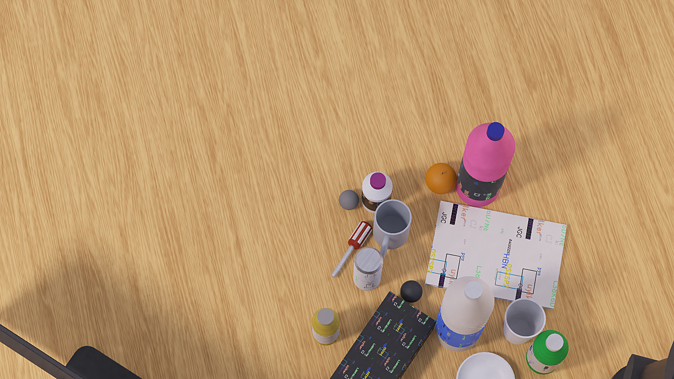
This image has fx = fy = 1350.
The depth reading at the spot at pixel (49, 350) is 2.56 meters.
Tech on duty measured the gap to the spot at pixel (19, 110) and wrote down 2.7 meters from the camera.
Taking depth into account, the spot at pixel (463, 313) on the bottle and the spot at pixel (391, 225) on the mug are 0.36 meters apart.
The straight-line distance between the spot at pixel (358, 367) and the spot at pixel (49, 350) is 0.59 meters.
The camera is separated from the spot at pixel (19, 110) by 2.7 meters.
